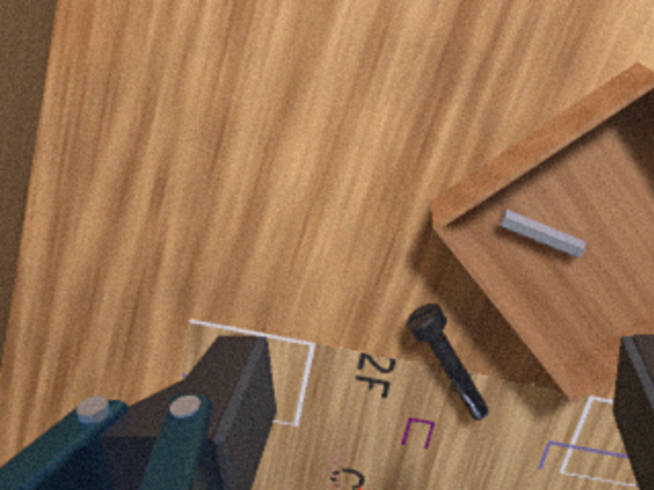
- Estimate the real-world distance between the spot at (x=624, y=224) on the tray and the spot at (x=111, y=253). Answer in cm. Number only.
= 19.7
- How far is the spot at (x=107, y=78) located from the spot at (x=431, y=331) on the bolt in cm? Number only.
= 14.8
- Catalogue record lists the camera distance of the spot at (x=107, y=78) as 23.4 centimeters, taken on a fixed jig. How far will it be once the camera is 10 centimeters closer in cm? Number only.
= 13.4
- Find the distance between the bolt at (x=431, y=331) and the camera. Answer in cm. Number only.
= 24.5
